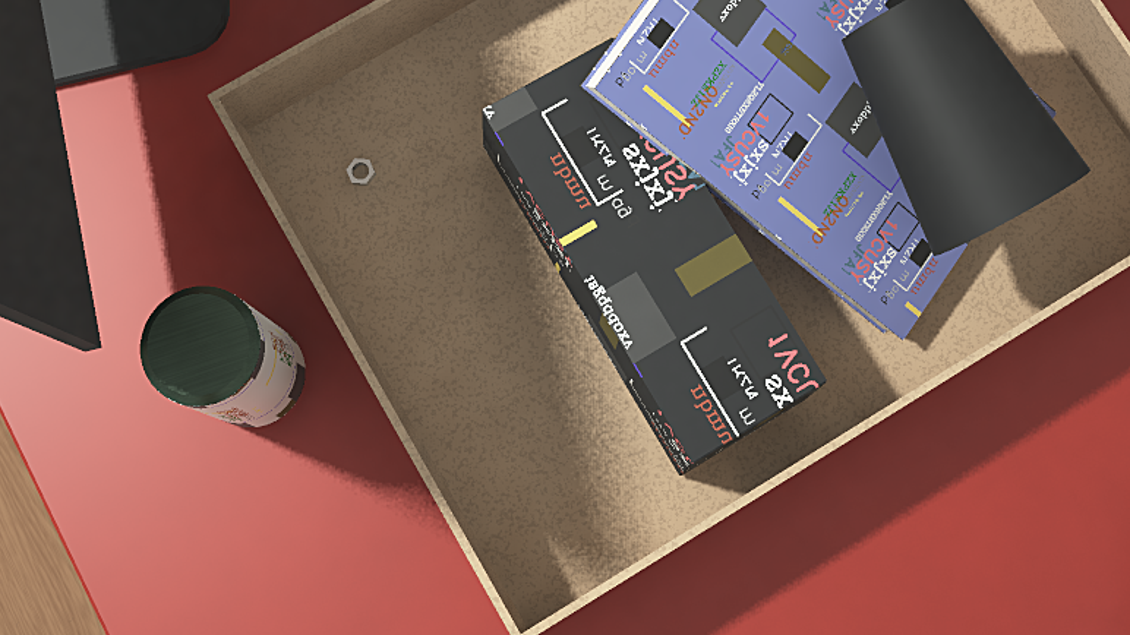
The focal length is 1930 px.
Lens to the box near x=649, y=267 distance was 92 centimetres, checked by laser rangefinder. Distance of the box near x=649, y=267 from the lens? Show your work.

Distance ≈ 92.0 cm (as stated)
Answer: 92.0 cm
